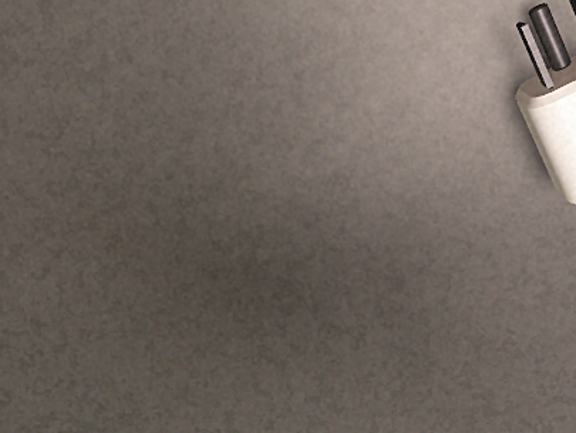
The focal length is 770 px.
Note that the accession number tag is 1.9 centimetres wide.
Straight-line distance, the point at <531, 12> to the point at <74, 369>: 15.8 centimetres.
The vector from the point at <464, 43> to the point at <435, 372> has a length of 9.2 centimetres.
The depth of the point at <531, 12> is 17.6 centimetres.
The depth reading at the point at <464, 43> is 18.8 centimetres.
